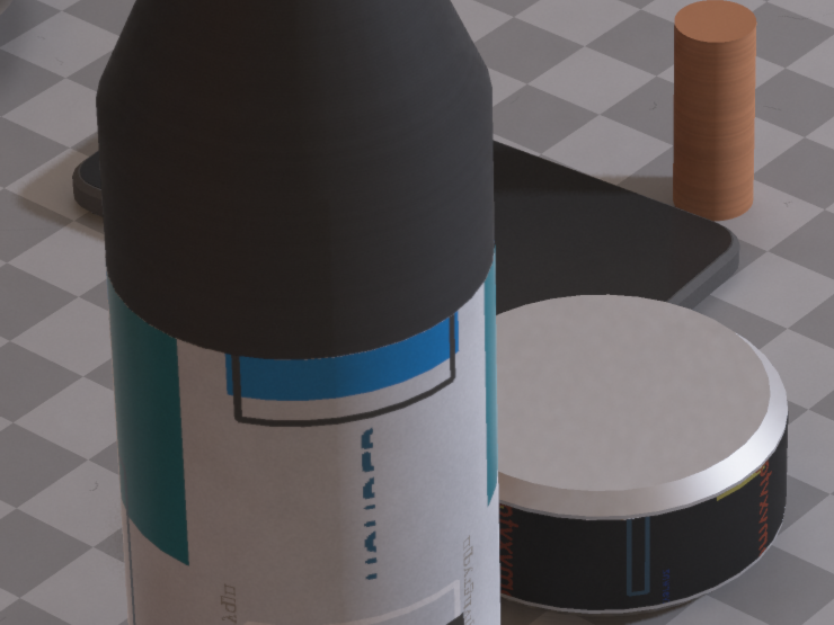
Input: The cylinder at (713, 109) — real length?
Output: ~5.6 cm
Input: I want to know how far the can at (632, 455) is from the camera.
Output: ~115.6 cm
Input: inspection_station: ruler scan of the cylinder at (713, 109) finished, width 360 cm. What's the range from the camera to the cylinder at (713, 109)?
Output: ~128.2 cm
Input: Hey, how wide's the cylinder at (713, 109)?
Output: That 360 cm doesn't fit this picture. I'd estimate 2 cm.
